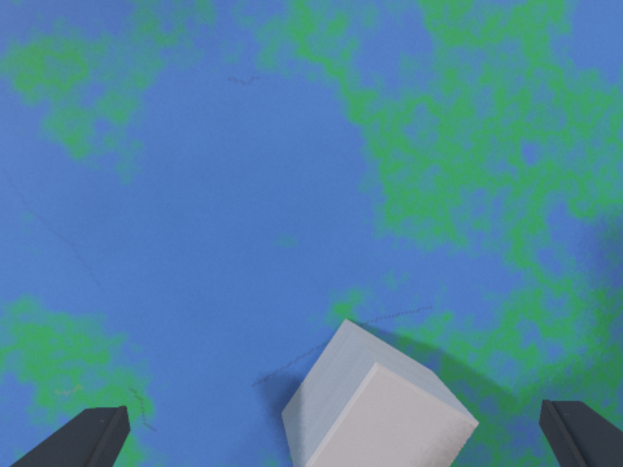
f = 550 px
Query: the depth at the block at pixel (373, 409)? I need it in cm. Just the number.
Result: 10.9
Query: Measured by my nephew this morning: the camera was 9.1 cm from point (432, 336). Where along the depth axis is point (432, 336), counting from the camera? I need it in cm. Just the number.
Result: 9.1
